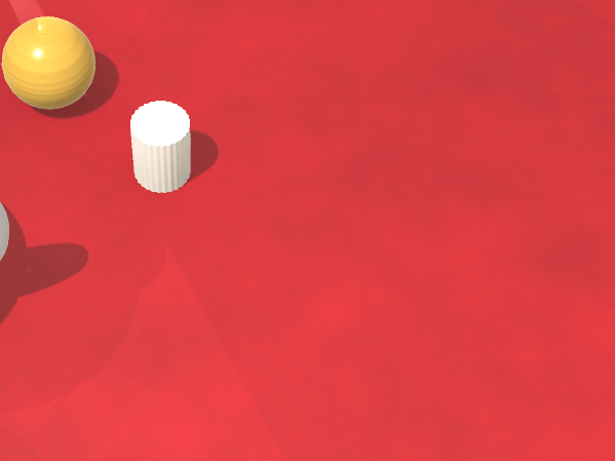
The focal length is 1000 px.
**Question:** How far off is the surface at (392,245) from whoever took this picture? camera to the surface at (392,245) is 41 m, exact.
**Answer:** I think there's been a mix-up: it looks like 41 centimetres, not 41 m.

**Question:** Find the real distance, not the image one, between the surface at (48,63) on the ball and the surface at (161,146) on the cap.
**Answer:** Around 6 centimetres.

